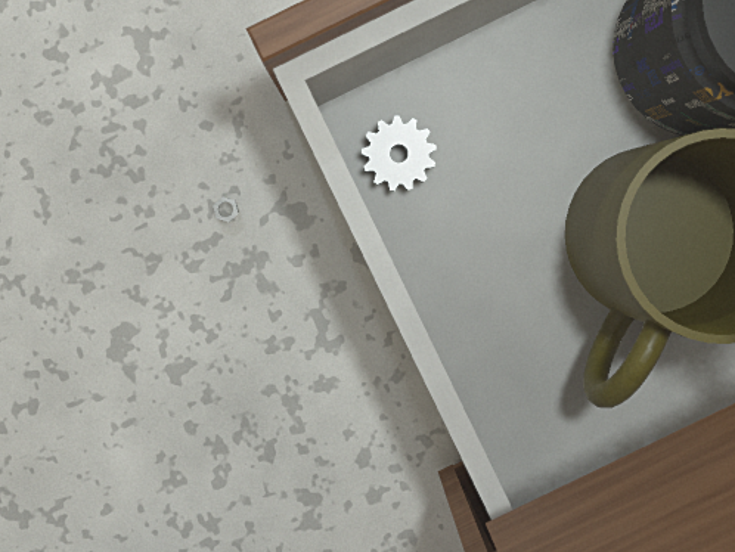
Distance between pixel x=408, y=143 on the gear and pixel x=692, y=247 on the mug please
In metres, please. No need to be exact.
roughly 0.13m
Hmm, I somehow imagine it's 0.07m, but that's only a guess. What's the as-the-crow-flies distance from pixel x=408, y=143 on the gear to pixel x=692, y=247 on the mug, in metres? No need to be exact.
roughly 0.13m
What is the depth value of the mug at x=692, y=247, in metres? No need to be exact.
roughly 0.52m
